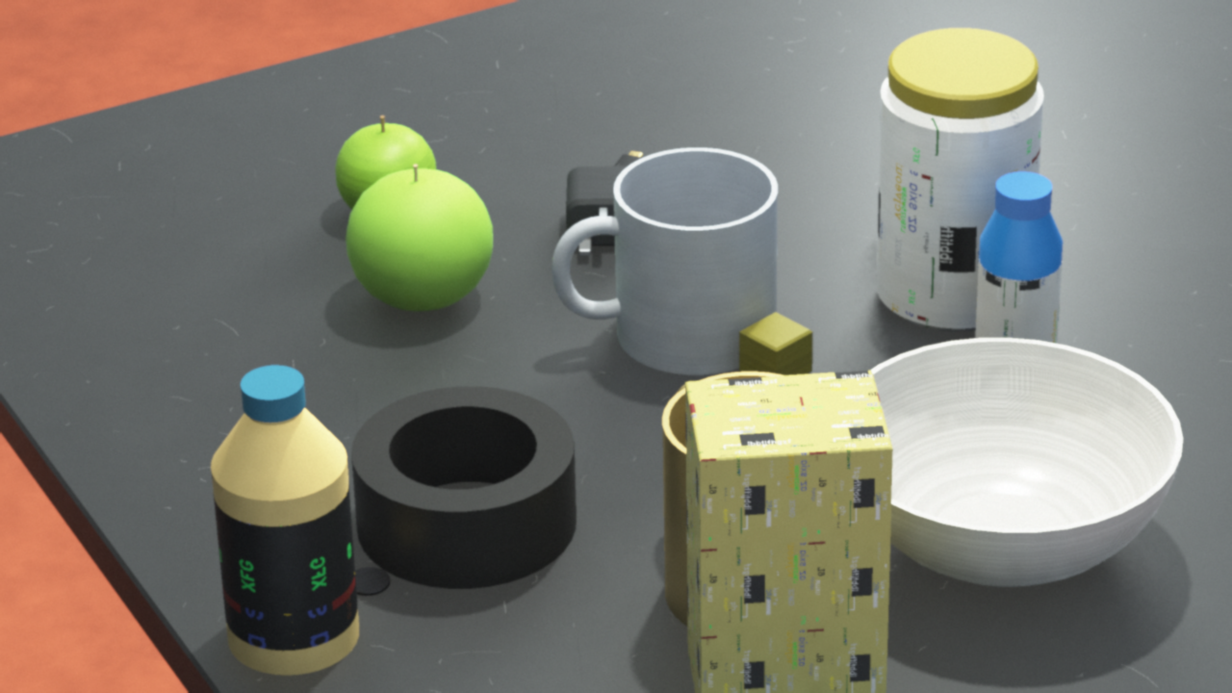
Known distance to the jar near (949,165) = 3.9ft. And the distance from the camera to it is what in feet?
3.9ft
